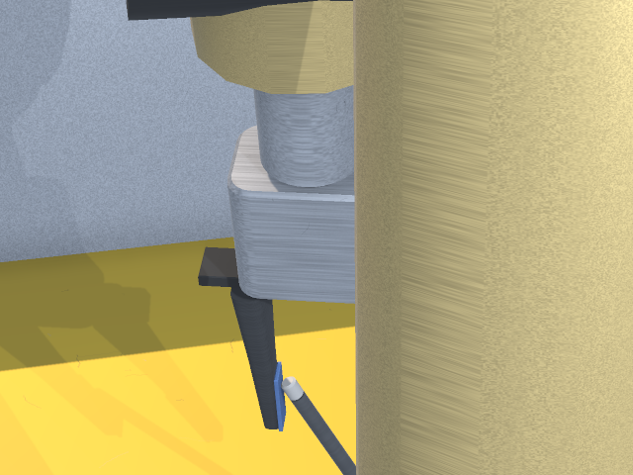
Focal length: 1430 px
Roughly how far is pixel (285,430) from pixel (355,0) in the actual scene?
~71.1 centimeters

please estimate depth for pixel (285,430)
Close to 96.3 centimeters.

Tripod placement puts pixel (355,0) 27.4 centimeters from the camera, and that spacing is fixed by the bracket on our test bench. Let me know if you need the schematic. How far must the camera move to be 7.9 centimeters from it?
That comes to 19.5 centimeters.

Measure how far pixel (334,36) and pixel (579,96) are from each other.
It comes to 23.3 centimeters.

